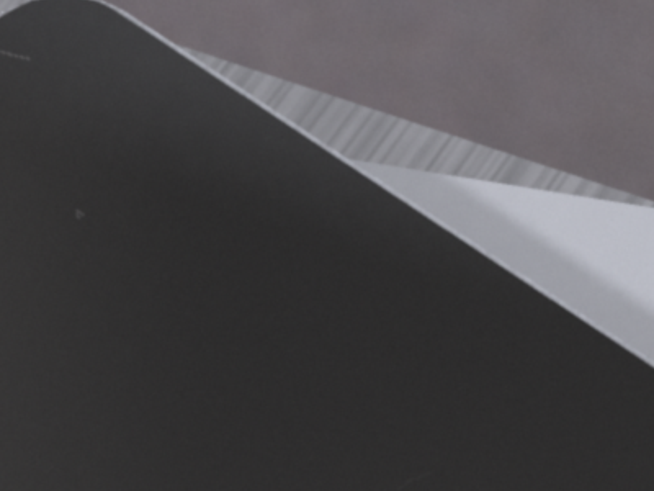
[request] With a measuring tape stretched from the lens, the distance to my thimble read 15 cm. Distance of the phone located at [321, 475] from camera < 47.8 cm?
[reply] no
